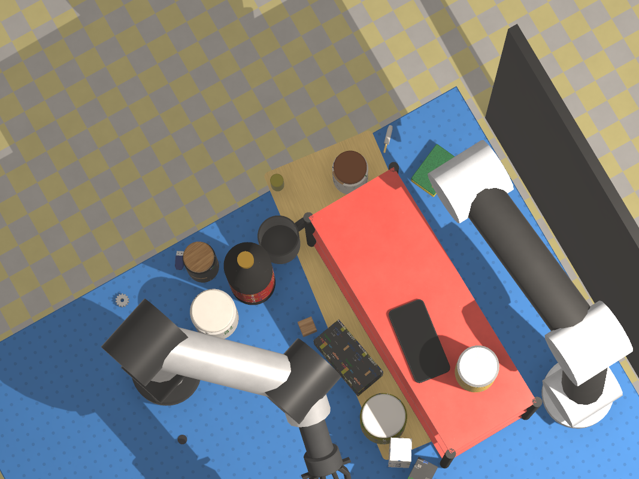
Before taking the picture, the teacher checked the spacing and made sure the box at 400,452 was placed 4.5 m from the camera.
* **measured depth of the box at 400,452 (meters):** 4.5
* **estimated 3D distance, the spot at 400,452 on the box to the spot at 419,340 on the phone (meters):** 0.23
